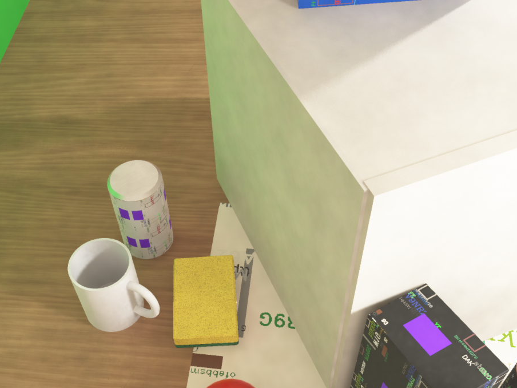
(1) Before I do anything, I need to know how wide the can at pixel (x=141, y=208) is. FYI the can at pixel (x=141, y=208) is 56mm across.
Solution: 56mm
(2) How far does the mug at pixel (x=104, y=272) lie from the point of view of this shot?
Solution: 702mm
